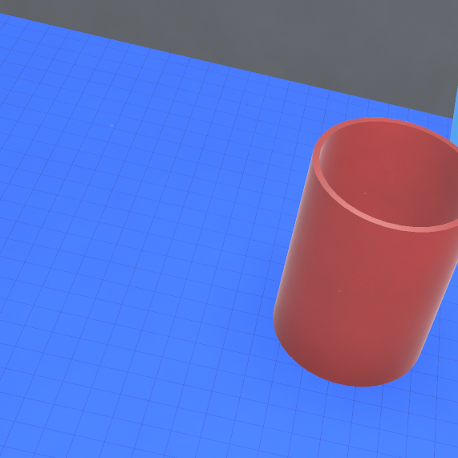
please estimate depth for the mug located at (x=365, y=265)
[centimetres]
roughly 43.2 cm
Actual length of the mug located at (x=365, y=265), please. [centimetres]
roughly 12.4 cm
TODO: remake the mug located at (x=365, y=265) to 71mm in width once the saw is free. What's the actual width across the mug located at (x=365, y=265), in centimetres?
roughly 7.2 cm
